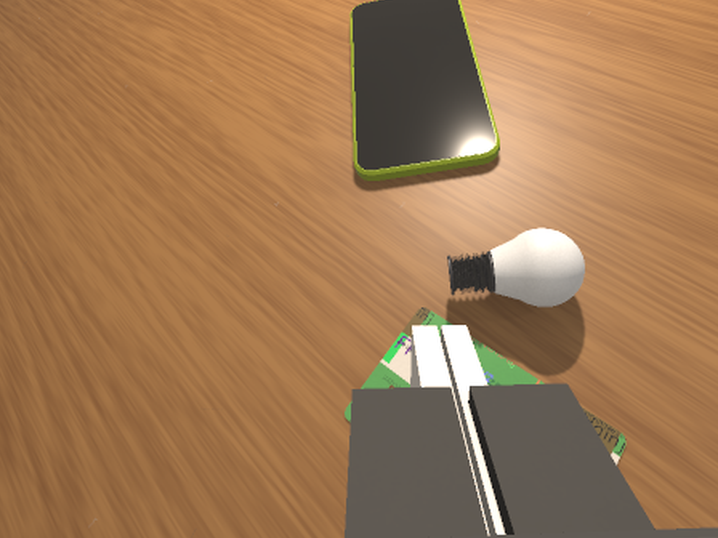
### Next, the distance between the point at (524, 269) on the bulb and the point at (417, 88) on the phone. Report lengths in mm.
133 mm

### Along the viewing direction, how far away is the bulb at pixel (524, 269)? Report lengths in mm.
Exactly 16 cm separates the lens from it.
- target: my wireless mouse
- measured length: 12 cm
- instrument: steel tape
160 mm

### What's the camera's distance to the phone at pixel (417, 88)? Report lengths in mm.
242 mm

